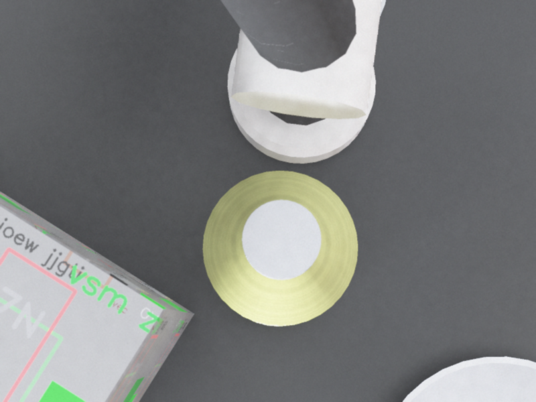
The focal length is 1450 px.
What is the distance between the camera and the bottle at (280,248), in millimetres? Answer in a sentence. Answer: The bottle at (280,248) sits about 553 millimeters away.
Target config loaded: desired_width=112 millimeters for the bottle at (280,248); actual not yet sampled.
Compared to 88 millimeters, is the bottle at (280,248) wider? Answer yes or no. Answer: No.
